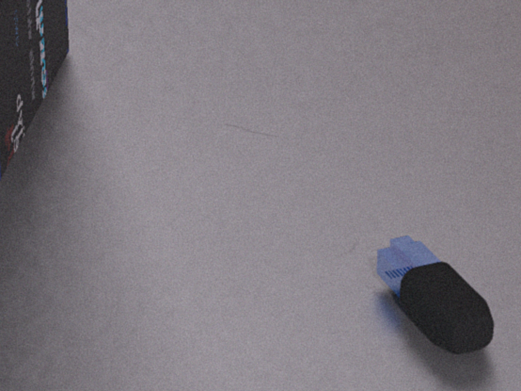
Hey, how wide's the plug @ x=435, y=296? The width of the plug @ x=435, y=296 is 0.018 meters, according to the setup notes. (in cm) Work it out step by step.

Actual span ~ 1.8 cm (as stated)
Answer: 1.8 cm
